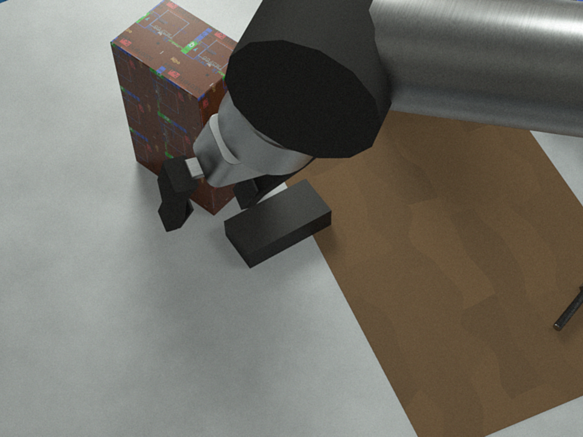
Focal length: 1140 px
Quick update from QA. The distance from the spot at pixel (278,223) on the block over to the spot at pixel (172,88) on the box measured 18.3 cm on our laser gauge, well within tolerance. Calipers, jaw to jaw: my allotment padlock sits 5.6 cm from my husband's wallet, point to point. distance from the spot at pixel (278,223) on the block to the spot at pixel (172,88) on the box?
18.3 cm.
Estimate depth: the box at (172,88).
105 cm.
